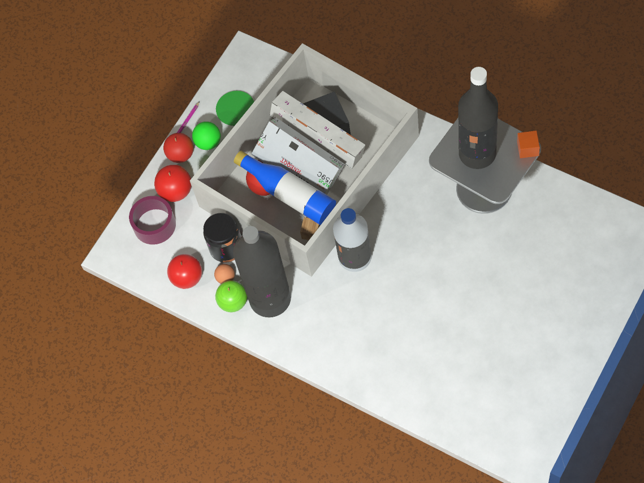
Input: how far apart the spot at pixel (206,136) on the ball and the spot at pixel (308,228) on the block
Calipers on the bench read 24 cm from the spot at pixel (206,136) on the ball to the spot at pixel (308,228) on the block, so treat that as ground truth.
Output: 24 cm.
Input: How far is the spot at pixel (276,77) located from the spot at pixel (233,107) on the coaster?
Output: ~12 cm.
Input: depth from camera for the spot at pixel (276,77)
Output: ~240 cm.
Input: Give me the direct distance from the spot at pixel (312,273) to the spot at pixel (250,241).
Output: ~25 cm.
